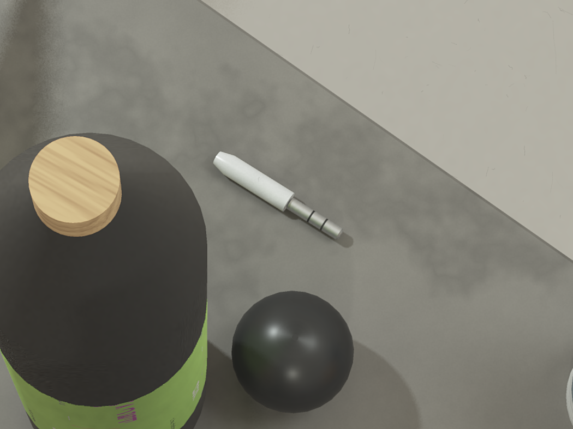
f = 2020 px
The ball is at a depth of 90.8 centimeters.
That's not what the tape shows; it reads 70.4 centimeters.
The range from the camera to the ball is 70.4 centimeters.
